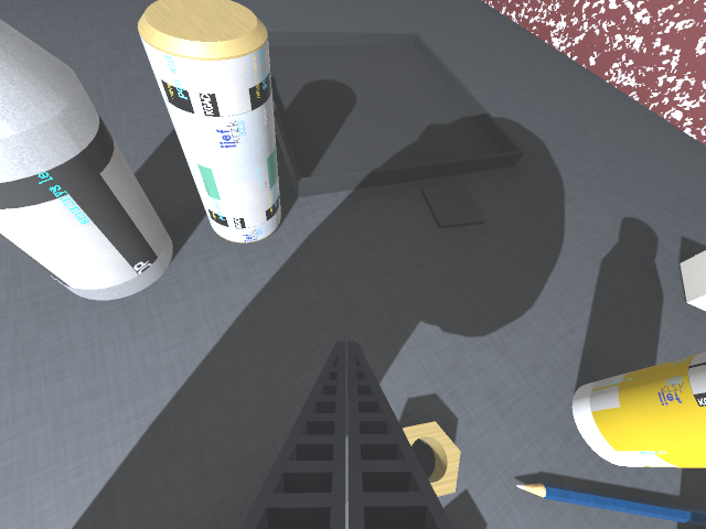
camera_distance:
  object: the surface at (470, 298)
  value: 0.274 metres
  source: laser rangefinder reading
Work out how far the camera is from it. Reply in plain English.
Depth: 0.274 metres.
